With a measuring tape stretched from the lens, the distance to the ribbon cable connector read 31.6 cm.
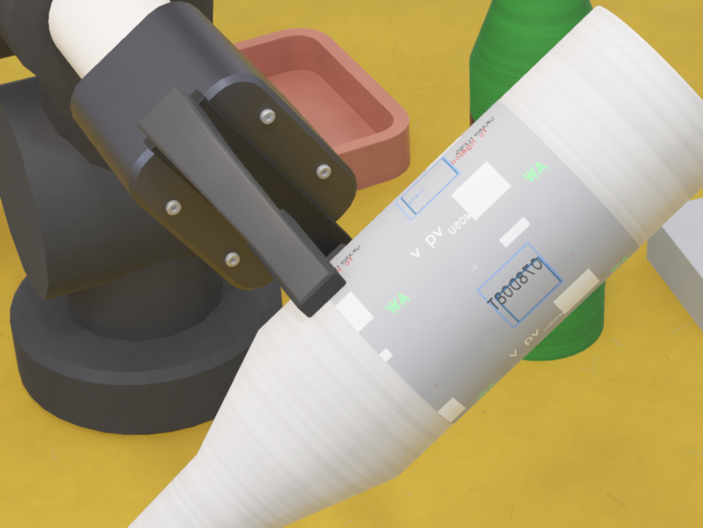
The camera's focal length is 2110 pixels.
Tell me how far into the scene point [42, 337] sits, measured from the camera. 91.8 cm
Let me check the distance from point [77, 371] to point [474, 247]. 34.6 cm
